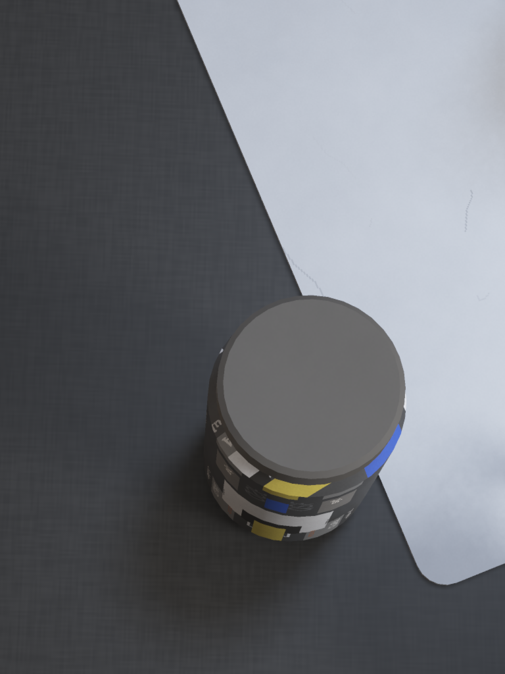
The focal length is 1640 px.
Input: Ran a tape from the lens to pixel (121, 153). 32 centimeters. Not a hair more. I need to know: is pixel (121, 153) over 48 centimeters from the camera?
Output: nope
